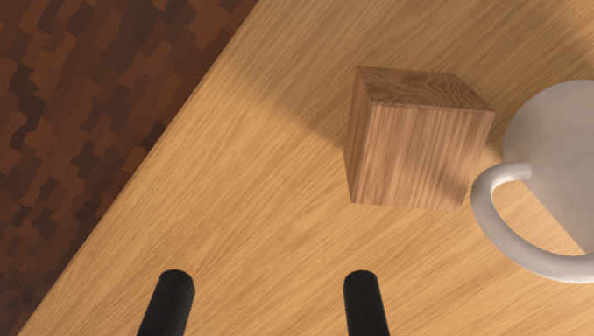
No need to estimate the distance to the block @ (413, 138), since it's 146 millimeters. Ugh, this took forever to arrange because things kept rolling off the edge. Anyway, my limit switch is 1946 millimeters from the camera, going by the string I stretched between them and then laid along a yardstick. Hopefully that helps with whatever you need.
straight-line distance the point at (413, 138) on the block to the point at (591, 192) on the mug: 67 millimeters
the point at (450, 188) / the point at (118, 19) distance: 791 millimeters
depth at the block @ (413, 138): 146 millimeters
